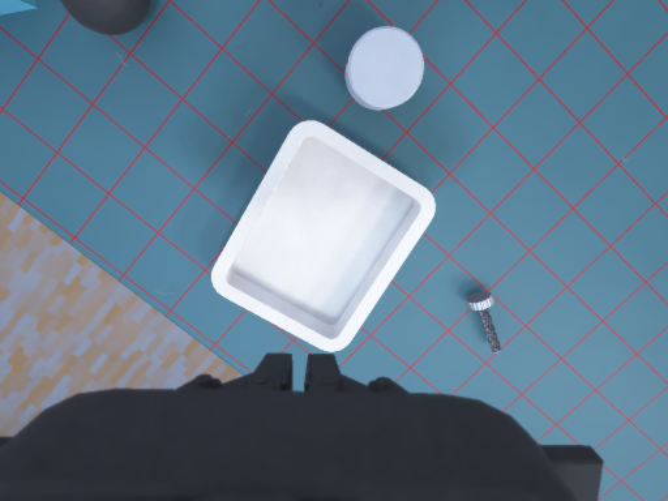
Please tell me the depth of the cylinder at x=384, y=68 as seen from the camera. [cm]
21.3 centimeters
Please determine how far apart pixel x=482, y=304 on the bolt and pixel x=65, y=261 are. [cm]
116.9 centimeters
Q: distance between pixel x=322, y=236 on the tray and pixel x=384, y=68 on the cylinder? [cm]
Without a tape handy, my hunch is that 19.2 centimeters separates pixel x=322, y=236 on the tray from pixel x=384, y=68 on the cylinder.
9.4 centimeters
